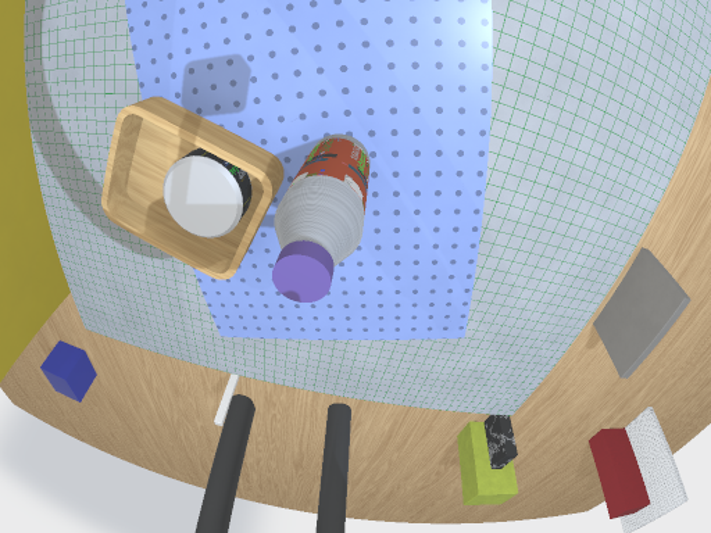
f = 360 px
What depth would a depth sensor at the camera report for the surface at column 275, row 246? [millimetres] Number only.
377

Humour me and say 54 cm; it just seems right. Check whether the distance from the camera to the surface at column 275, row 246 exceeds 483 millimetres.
no

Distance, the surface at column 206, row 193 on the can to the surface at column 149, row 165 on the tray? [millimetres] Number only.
93

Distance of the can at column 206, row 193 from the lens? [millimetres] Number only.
303

